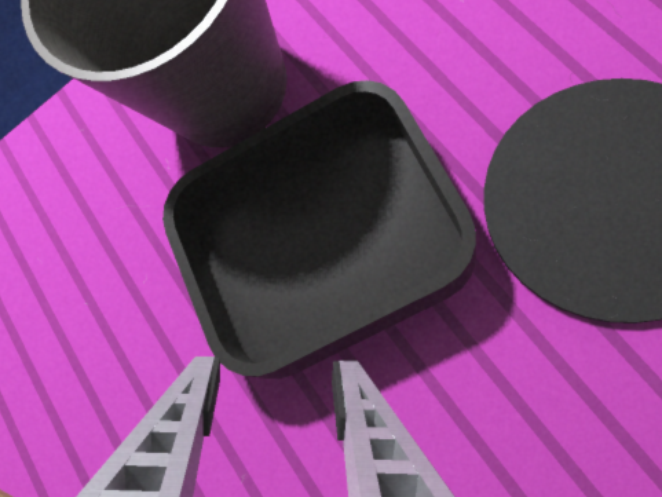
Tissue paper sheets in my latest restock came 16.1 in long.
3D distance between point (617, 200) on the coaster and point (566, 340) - 2.1 in
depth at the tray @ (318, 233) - 10 in
